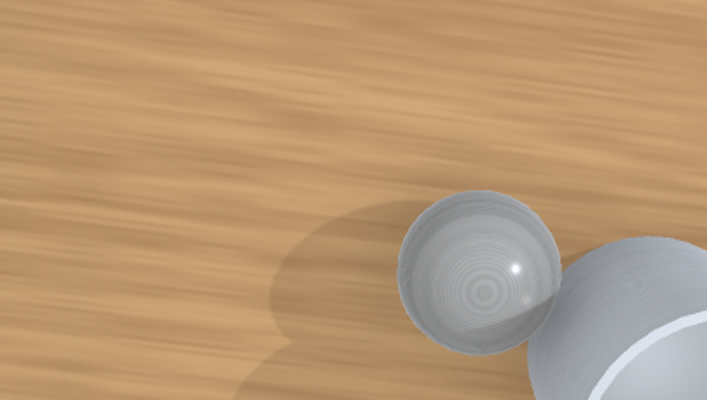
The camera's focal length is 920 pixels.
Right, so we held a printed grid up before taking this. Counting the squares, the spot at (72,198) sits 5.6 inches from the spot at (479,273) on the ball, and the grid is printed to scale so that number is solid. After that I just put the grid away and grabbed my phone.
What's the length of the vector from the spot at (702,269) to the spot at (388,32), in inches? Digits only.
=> 4.9
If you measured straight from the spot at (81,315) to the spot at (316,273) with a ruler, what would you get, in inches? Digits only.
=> 3.2
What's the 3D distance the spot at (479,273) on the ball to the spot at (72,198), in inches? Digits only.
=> 5.6
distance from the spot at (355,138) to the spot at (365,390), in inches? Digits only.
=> 3.4
